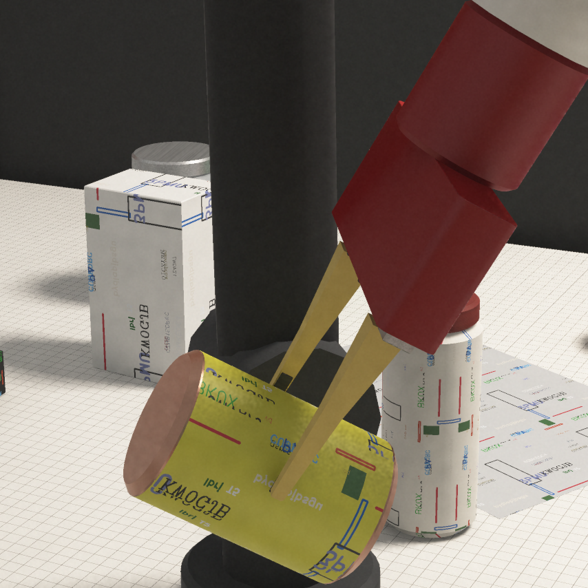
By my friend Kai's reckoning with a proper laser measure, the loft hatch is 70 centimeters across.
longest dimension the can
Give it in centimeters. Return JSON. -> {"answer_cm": 12.5}
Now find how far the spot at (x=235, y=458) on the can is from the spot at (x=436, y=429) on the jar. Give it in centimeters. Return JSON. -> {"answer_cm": 30.2}
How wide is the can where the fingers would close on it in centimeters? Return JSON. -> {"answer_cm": 7.2}
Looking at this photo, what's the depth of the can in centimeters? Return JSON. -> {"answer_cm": 73.4}
